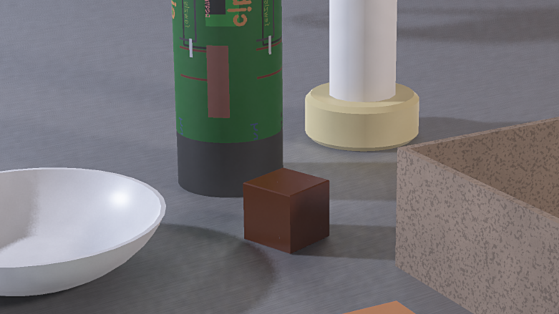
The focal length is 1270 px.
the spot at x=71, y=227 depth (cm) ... 81.3
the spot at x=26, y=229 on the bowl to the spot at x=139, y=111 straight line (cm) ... 29.2
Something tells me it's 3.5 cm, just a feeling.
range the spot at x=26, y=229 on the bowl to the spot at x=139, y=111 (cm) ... 29.2
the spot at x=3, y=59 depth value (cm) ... 127
